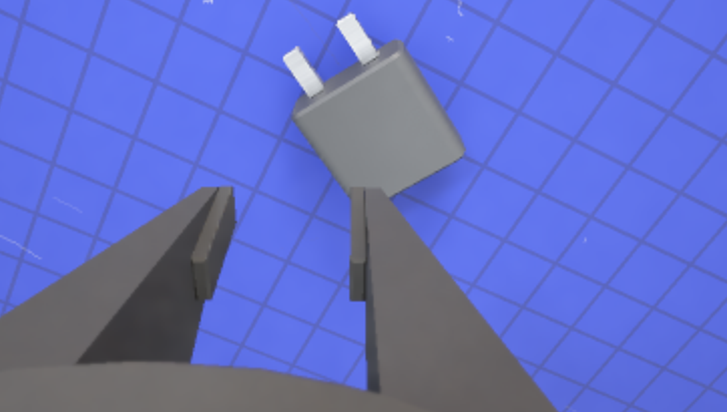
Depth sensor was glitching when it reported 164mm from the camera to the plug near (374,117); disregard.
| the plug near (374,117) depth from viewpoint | 204mm |
